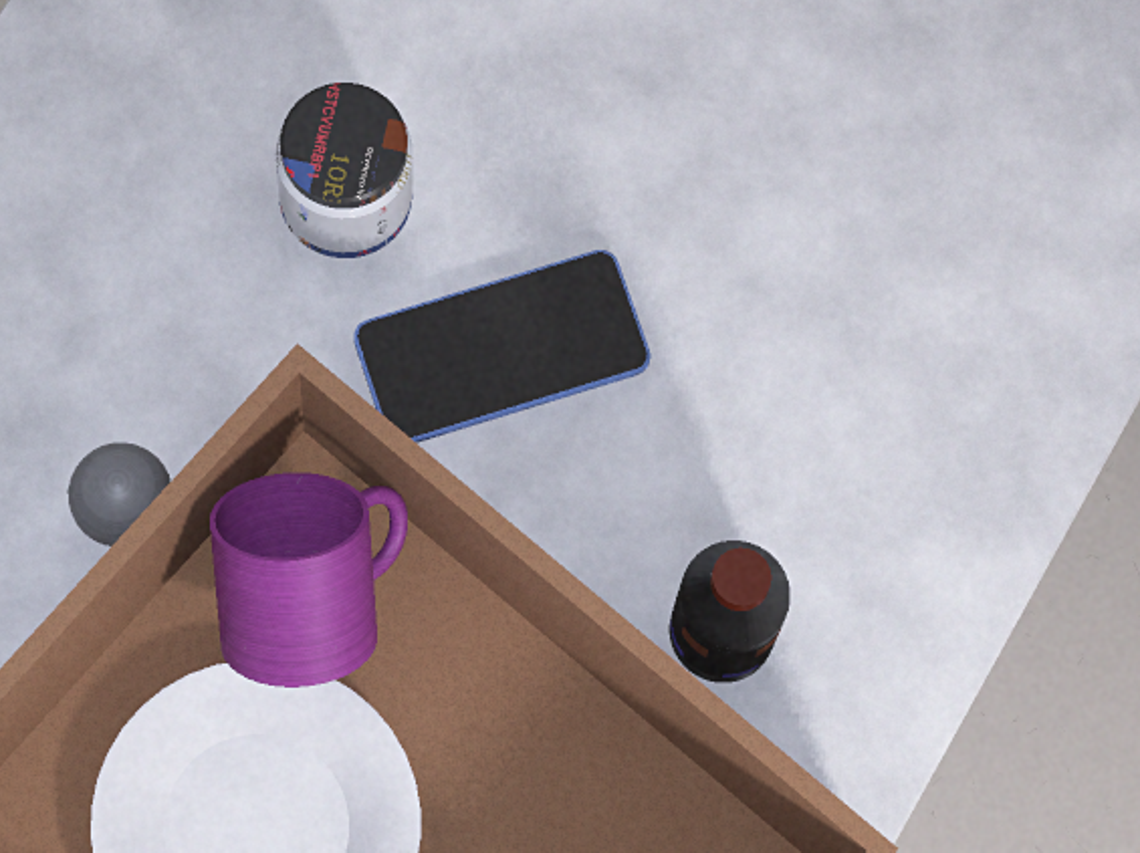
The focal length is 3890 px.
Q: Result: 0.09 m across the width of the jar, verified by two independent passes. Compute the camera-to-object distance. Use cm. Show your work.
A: Real span = 9.0 cm (given)
Edges: (277, 170), (412, 170)
Span in the image = 412 − 277 = 135 px
Depth = focal length × real span ÷ span in the image = 3890 × 9.0 ÷ 135 = 259.3 cm
